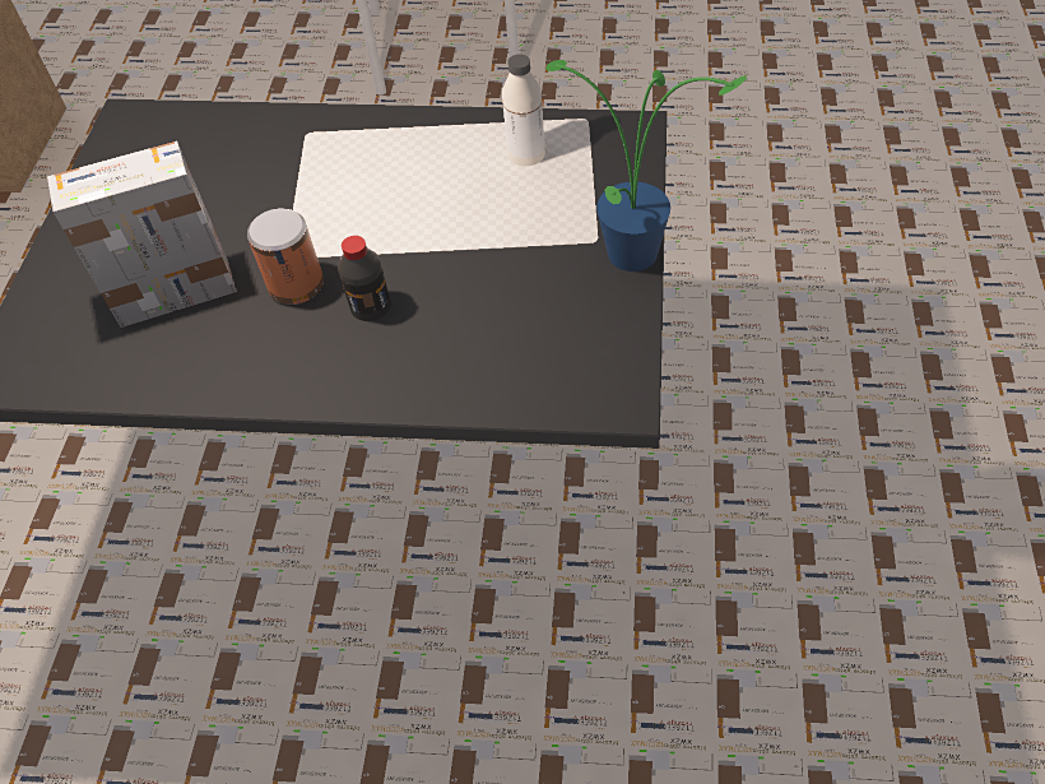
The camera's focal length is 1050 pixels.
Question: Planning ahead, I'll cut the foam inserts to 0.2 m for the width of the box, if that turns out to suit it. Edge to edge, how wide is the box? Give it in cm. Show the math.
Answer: Depth ≈ 127.6 cm
Opposite edges: (78, 254), (207, 214)
Apparent span = sqrt((207 - 78)^2 + (254 - 214)^2) = 135 px
Physical span = depth * apparent span / focal length = 127.6 * 135 / 1050 = 16.4 cm
